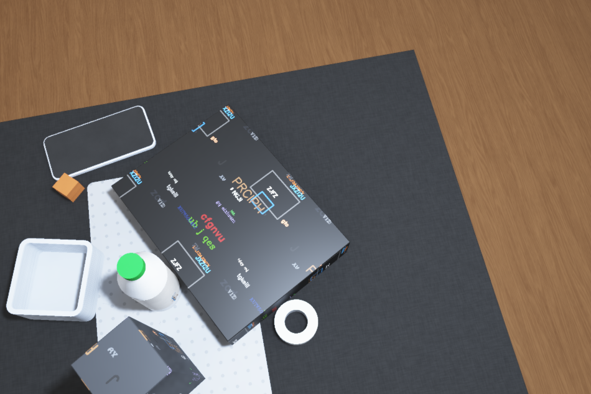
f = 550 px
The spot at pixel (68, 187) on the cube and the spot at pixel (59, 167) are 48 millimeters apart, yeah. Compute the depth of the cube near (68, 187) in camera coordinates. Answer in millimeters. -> 737
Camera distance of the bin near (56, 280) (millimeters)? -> 714
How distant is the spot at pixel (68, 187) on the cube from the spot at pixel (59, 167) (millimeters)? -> 48
